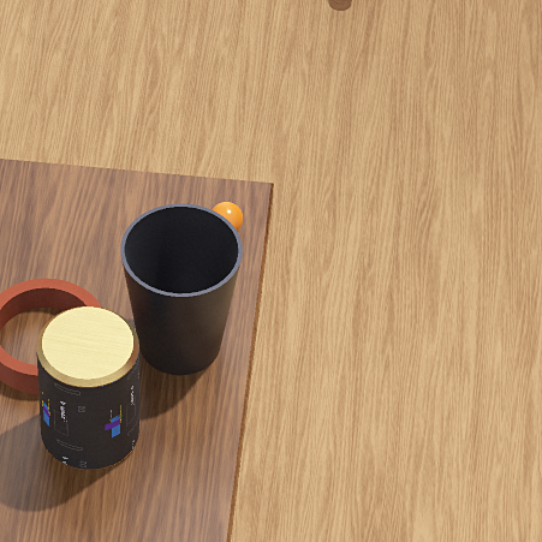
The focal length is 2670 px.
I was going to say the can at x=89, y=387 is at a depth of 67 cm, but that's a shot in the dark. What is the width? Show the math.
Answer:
Depth ~ 193.1 cm
Edges: (39, 388), (138, 388)
Size in the image = 138 - 39 = 99 px
Physical size = depth * size in the image / focal length = 193.1 * 99 / 2670 = 7.2 cm
